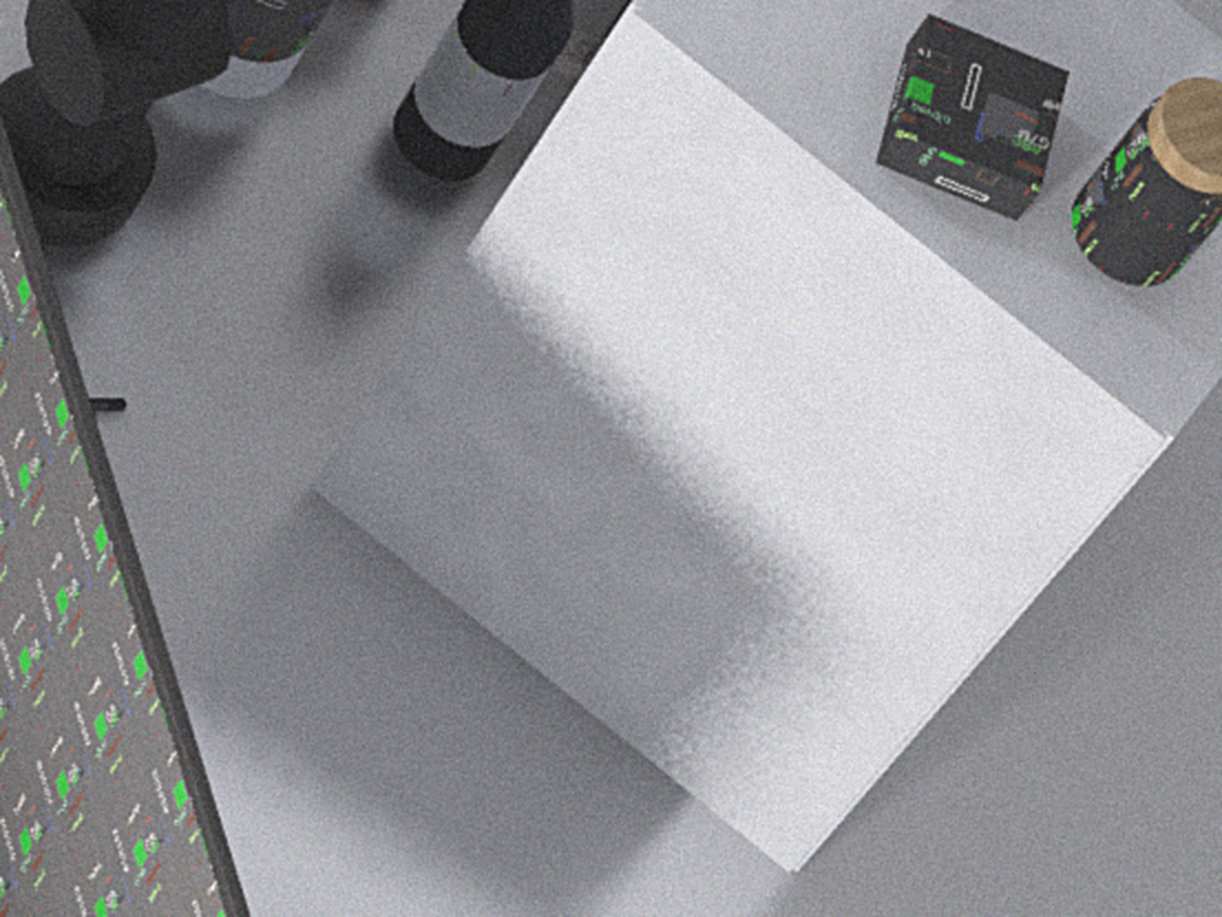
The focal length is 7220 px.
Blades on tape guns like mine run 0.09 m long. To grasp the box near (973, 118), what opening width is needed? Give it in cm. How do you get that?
Depth ≈ 352.8 cm
Endpoints: (896, 86), (1049, 149)
Span in the image = √((1049 − 896)² + (149 − 86)²) = 165 px
Physical span = depth × span in the image ÷ focal length = 352.8 × 165 ÷ 7220 = 8.1 cm
